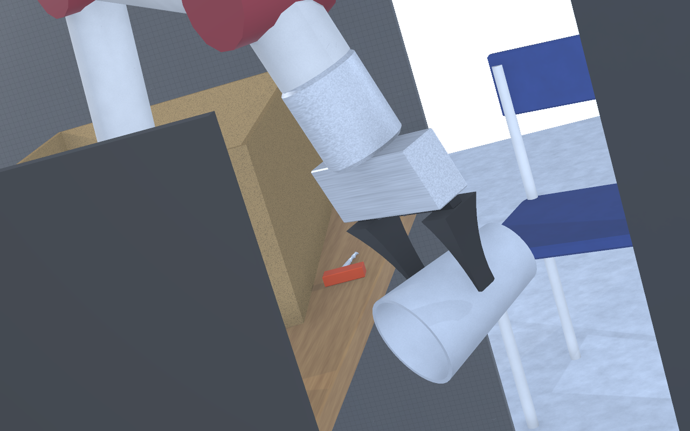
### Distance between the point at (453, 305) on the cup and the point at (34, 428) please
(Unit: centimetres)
Around 50.6cm.

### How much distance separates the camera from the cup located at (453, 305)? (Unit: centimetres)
Around 87.5cm.

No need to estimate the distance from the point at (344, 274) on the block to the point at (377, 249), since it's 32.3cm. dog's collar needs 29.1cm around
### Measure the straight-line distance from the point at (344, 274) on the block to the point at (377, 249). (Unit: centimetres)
32.3cm.

